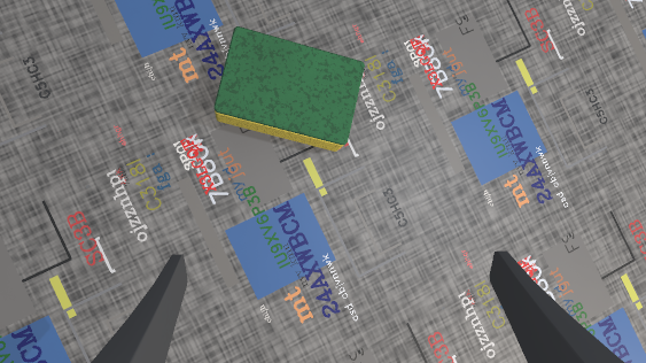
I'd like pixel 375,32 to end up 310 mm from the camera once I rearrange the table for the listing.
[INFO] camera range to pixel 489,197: 389 mm
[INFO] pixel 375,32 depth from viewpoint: 386 mm
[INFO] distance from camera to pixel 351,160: 372 mm
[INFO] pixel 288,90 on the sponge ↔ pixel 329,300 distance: 157 mm
